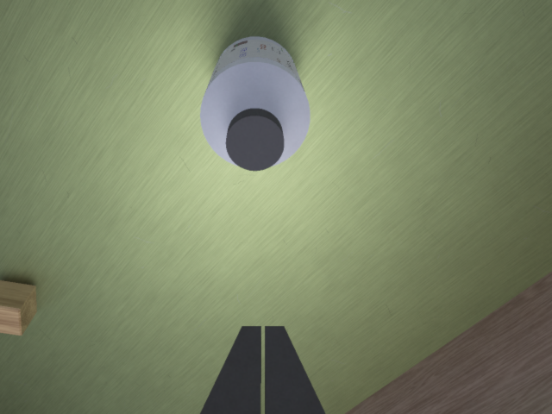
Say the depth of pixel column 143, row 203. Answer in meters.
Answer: 0.388
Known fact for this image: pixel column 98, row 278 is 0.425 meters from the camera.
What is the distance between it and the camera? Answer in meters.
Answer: 0.425
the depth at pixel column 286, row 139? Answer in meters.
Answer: 0.242
